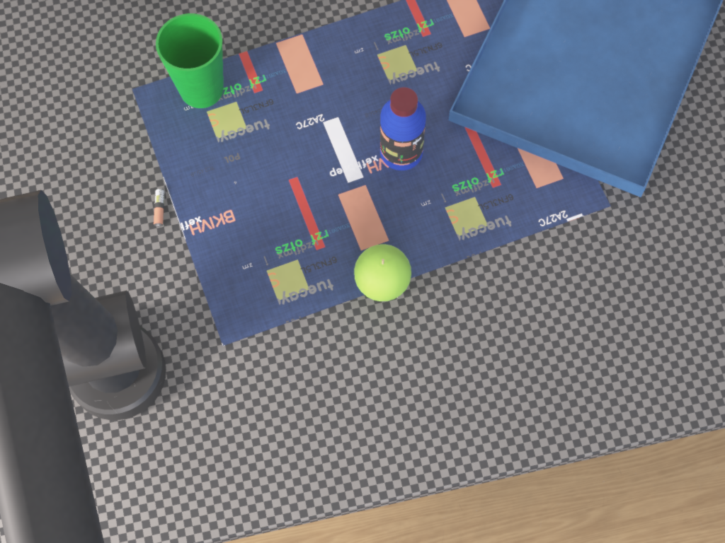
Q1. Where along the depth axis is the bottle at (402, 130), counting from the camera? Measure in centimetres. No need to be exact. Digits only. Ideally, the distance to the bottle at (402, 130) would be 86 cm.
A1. 132

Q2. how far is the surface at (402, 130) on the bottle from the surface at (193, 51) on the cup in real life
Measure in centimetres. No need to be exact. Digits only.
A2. 29

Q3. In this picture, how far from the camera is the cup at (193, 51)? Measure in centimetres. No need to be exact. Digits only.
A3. 141

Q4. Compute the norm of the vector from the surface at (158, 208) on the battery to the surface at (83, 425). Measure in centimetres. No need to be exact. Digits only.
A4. 27

